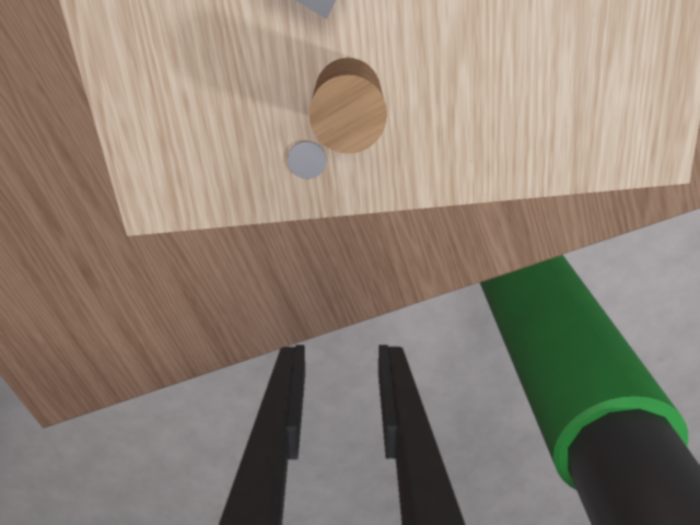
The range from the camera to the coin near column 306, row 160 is 335 millimeters.
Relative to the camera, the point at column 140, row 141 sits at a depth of 332 millimeters.
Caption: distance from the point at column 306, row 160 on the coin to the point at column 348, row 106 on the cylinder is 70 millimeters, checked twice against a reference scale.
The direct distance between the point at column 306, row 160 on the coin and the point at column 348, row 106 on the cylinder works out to 70 millimeters.
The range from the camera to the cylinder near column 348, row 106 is 268 millimeters.
